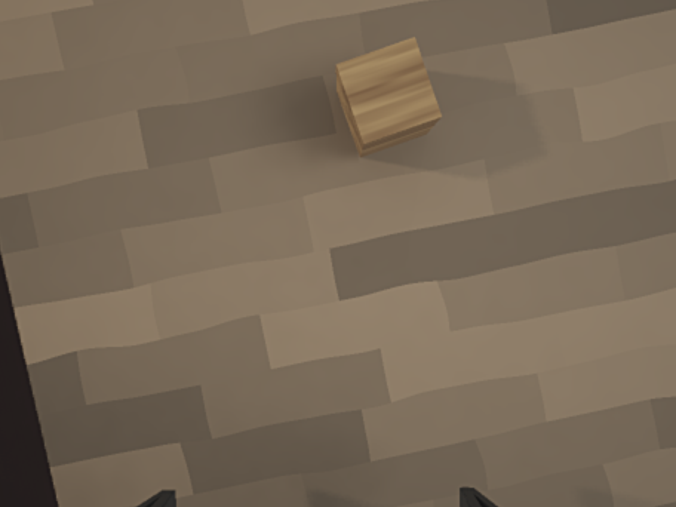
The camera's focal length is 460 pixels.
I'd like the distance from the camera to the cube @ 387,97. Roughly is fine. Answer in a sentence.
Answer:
That's 0.16m.
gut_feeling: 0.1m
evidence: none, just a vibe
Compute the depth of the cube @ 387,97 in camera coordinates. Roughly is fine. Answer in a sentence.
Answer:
It's about 0.16m away.
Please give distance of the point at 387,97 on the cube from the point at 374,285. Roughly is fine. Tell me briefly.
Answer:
Around 0.07m, point to point.
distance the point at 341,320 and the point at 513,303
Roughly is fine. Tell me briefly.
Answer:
approx 0.07m
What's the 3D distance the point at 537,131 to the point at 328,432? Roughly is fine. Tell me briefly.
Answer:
Close to 0.15m.
